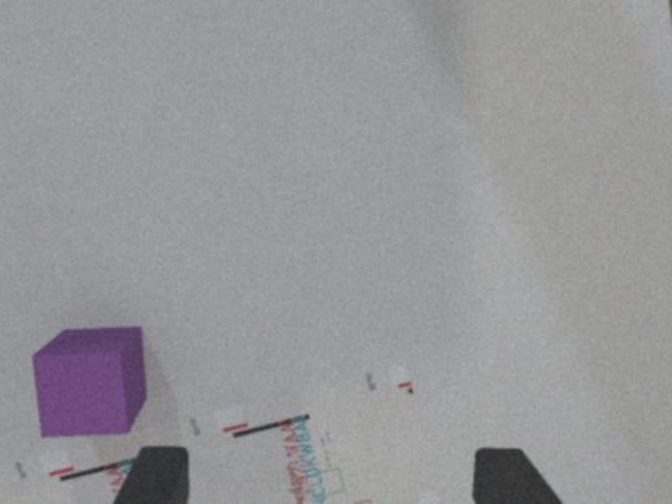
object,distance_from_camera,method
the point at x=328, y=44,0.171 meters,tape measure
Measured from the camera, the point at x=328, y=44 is 0.171 meters away.
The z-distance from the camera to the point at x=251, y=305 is 0.182 meters.
